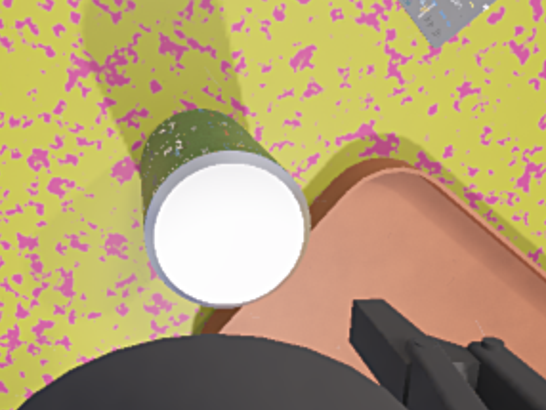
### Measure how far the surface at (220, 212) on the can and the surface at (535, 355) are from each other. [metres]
~0.285 metres.

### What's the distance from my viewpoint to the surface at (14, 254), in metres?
~0.351 metres.

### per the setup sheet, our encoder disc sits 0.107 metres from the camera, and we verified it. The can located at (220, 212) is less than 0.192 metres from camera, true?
No.

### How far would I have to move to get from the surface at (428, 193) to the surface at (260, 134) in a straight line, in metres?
~0.105 metres.

